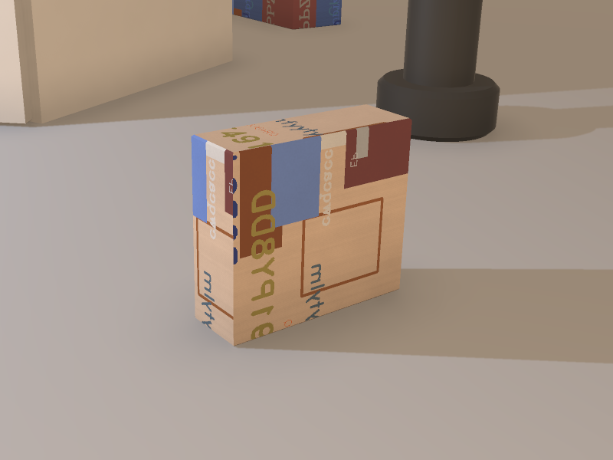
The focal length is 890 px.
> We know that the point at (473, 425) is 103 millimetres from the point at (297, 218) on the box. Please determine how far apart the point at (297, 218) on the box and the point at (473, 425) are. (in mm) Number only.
103
